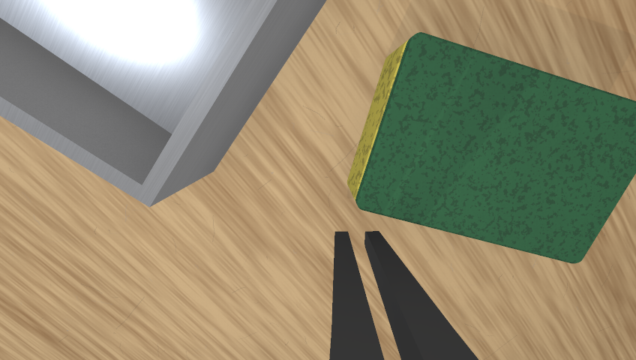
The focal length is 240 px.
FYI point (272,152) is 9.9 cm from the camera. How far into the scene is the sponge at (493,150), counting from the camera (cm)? 7.3 centimeters
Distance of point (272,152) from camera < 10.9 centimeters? yep
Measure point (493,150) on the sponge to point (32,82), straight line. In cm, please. 12.9 centimeters
